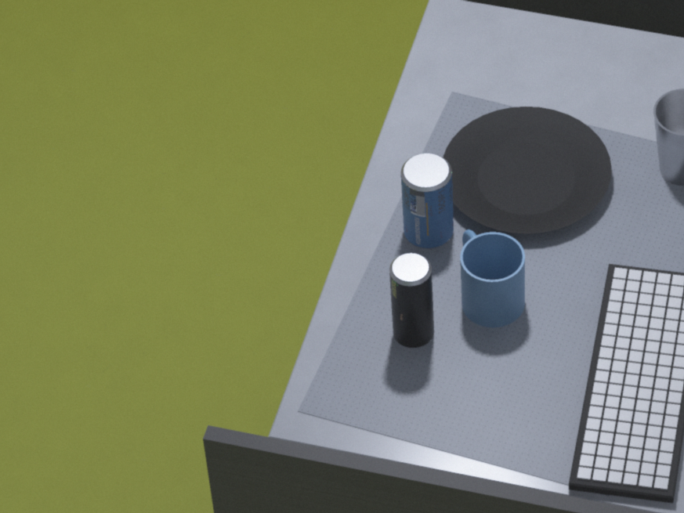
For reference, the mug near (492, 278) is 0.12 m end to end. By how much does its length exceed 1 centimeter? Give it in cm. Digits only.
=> 11
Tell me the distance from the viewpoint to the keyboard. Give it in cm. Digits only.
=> 354
